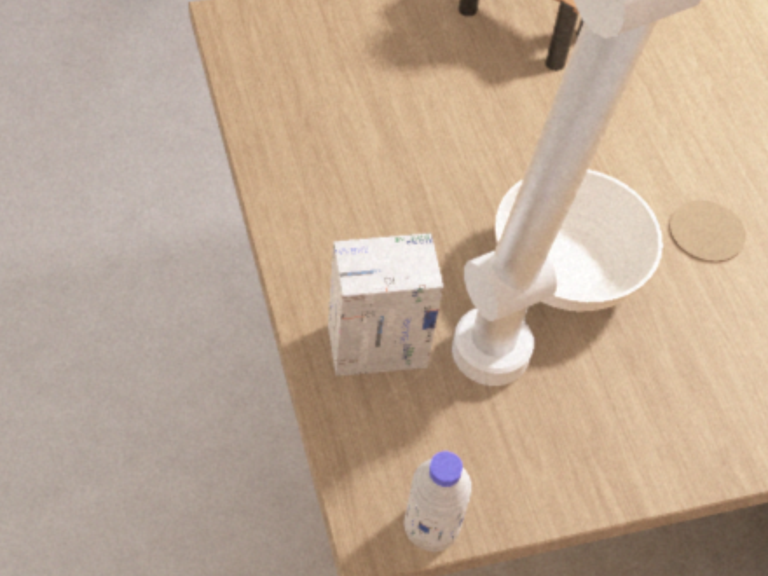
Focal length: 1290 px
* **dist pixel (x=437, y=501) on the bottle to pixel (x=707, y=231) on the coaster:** 1.7 feet
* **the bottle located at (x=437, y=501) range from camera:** 4 feet
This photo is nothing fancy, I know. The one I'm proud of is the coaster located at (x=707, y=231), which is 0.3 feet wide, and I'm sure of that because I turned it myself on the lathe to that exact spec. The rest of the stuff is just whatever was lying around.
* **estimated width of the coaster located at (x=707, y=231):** 0.3 feet
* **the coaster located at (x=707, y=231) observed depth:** 5.3 feet
